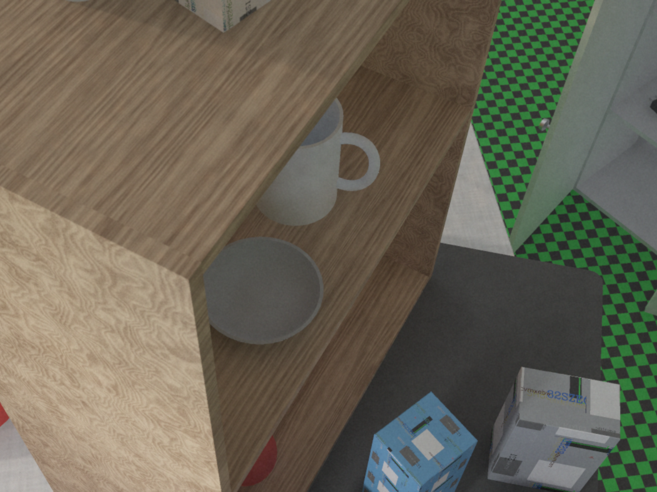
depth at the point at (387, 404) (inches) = 42.5
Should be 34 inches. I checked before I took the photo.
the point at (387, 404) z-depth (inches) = 34
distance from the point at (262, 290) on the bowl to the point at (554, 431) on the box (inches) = 10.9
